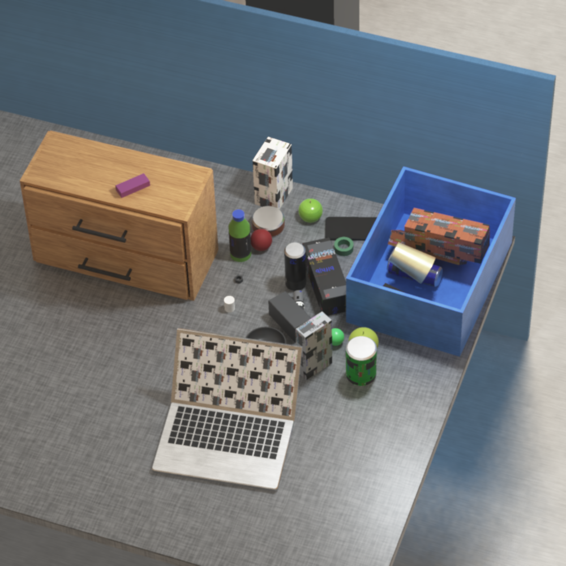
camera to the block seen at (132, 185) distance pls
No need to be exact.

5.2 m.

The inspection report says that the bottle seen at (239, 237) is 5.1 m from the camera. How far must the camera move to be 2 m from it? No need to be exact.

3.1 m.

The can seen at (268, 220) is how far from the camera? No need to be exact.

5.2 m.

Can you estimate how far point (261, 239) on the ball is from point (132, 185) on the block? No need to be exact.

0.4 m.

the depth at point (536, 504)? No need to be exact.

5.5 m.

